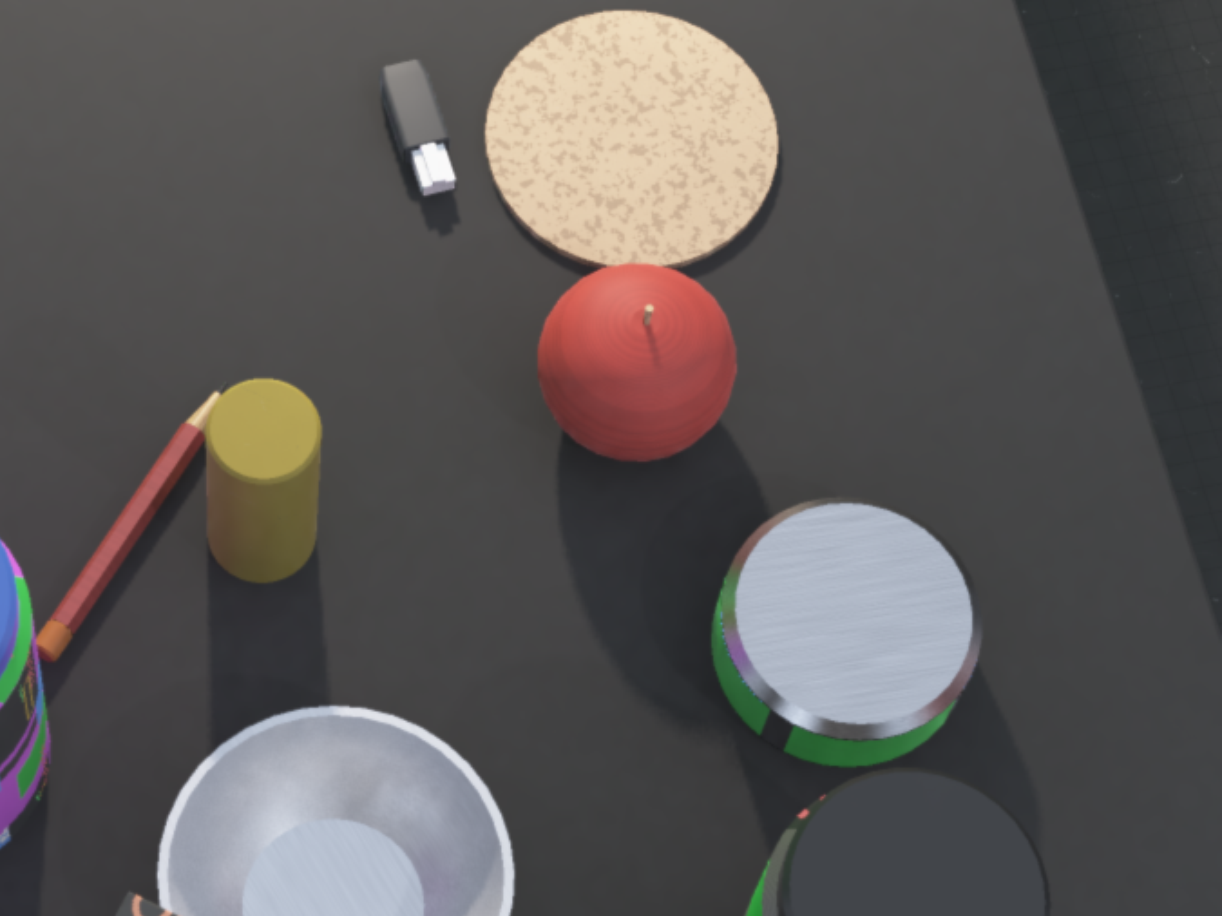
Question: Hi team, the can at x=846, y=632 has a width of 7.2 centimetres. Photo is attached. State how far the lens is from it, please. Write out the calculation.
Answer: Real size ~ 7.2 cm (given)
Endpoints: (729, 574), (962, 690)
Apparent size = sqrt((962 - 729)**2 + (690 - 574)**2) = 260 px
Focal length ~ 3590 px
Depth = focal length * real size / apparent size = 3590 * 7.2 / 260 = 99.4 cm
